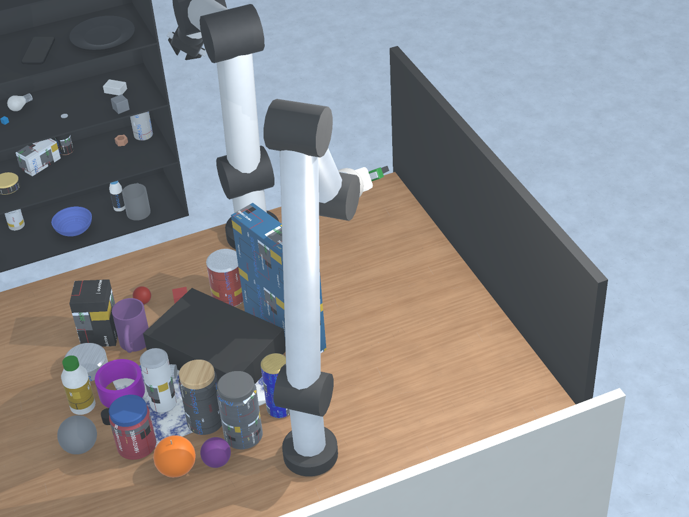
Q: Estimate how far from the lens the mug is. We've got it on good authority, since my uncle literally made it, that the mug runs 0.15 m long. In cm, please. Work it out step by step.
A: Physical span ≈ 15.0 cm (given)
Opposite edges: (125, 298), (138, 350)
Span in the image = √((138 − 125)² + (350 − 298)²) = 54 px
Focal length ≈ 1210 px
Depth = focal length × physical span / span in the image = 1210 × 15.0 / 54 = 336.1 cm
